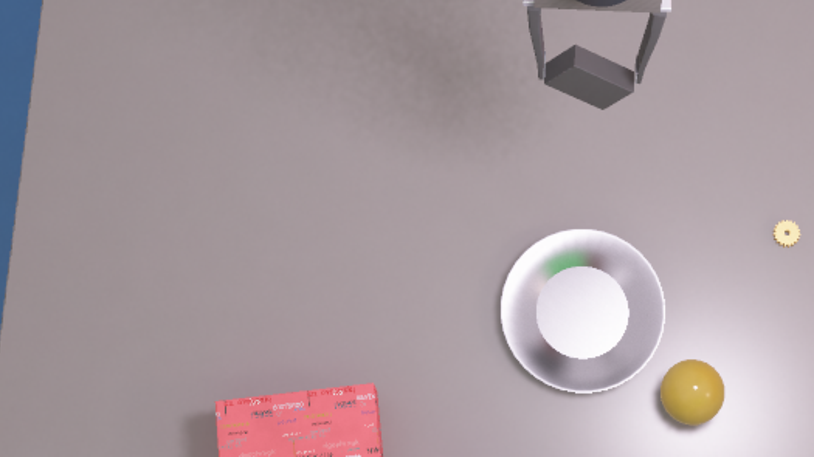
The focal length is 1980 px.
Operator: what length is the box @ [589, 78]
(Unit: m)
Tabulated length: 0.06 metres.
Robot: 0.06 metres
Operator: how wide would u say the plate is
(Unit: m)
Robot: 0.13 metres
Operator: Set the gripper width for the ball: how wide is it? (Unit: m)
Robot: 0.05 metres
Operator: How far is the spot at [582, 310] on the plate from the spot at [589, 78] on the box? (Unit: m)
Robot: 0.31 metres
